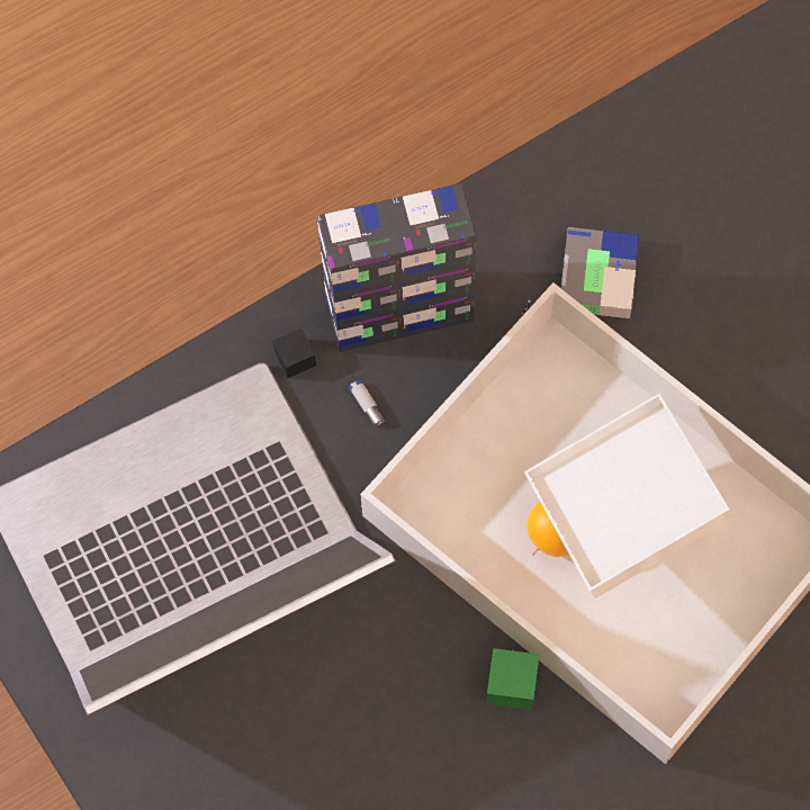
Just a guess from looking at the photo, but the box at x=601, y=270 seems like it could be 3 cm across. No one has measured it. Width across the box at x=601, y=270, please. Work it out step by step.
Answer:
Depth: about 279.1 cm
Endpoints: (564, 268), (633, 276)
Size in the image = sqrt((633 - 564)^2 + (276 - 268)^2) = 69 px
Focal length: about 2650 px
Actual size = depth * size in the image / focal length = 279.1 * 69 / 2650 = 7.3 cm
